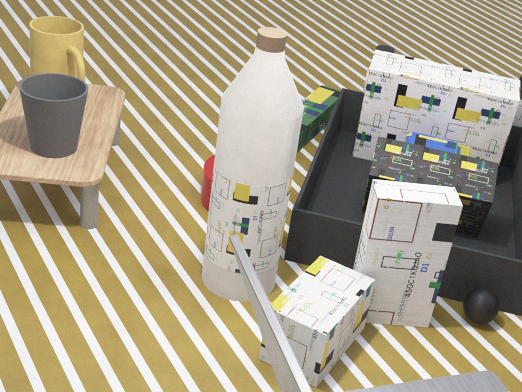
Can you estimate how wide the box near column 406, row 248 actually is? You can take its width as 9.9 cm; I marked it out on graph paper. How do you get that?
True size ~ 9.9 cm (as stated)
Answer: 9.9 cm
